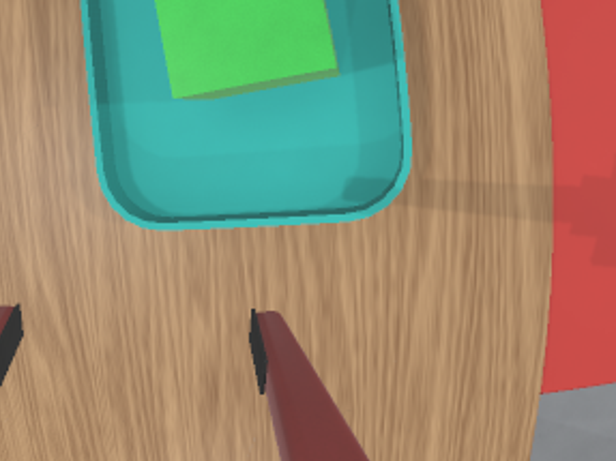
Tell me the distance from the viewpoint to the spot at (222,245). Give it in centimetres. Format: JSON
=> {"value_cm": 27.8}
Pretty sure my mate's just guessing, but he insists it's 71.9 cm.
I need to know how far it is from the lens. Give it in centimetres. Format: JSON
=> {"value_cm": 27.8}
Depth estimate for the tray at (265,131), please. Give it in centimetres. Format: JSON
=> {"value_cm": 26.2}
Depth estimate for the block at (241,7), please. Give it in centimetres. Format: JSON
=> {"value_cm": 19.4}
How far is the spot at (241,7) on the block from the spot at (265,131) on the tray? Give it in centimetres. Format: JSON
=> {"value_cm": 7.6}
